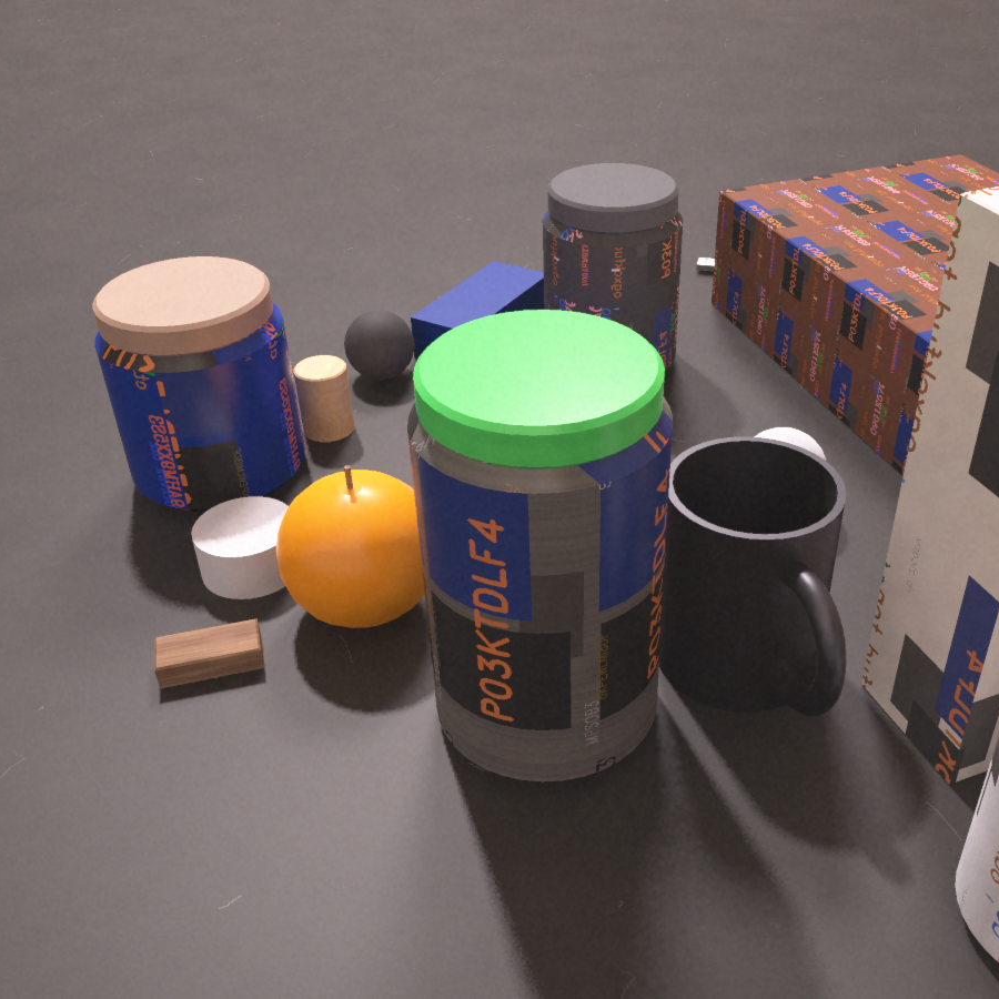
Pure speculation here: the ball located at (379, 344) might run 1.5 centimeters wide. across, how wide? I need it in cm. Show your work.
Distance ≈ 63.4 cm
Edge pixels: (344, 344), (413, 344)
Apparent size = 413 − 344 = 69 px
Focal length ≈ 1130 px
Physical size = distance × apparent size / focal length = 63.4 × 69 / 1130 = 3.9 cm
